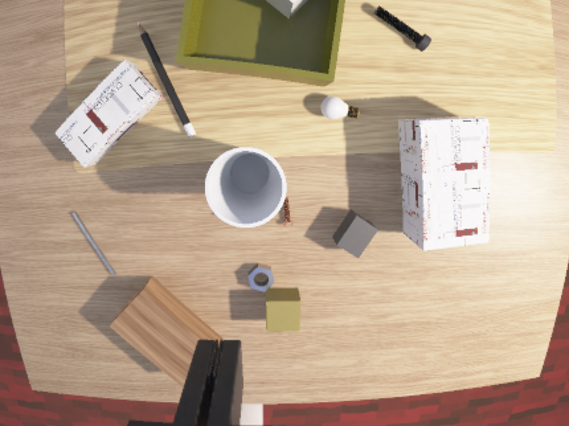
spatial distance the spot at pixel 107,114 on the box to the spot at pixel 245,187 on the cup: 15.8 cm
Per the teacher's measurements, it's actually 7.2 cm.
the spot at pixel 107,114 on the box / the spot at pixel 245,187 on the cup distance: 7.2 cm
